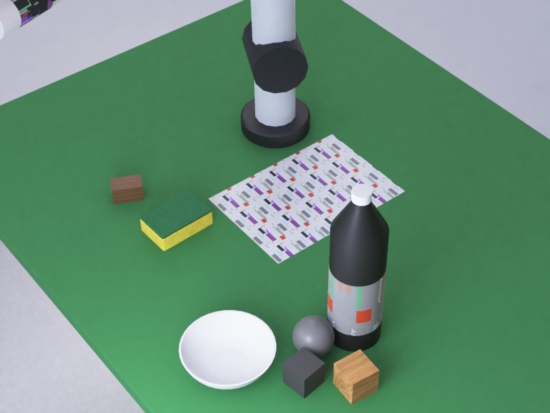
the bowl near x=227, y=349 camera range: 5.8 feet
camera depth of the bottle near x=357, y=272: 5.4 feet
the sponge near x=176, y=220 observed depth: 6.4 feet
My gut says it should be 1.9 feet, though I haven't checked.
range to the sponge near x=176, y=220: 6.4 feet
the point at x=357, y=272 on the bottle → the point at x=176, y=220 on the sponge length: 1.4 feet
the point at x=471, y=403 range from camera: 5.6 feet
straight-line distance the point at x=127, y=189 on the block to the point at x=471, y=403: 2.4 feet
